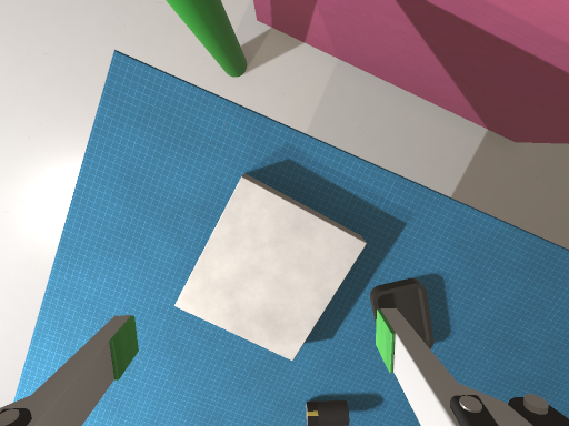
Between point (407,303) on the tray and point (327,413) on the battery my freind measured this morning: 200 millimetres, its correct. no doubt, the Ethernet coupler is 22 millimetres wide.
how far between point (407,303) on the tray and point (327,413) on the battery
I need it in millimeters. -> 200 millimetres
